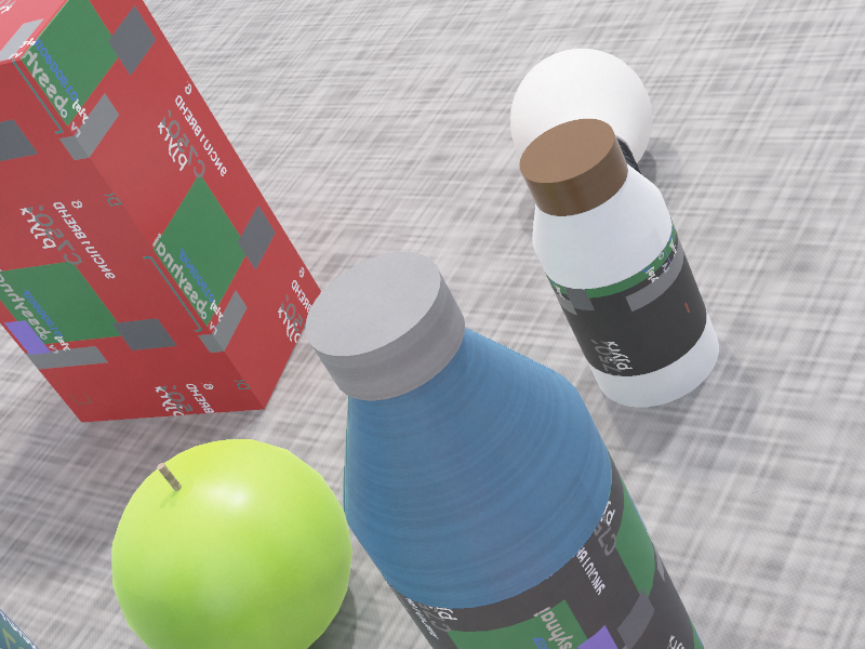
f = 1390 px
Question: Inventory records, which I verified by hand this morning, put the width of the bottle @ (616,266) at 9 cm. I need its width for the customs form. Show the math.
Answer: Physical size = 9.0 cm (from the question)
There's nothing to calculate: the width is 9.0 cm.
